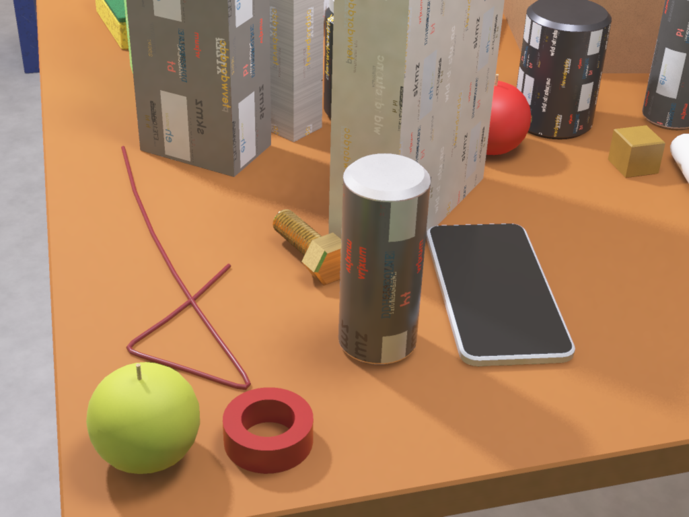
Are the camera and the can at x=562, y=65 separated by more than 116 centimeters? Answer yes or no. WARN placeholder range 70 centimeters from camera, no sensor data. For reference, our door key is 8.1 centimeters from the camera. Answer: No.
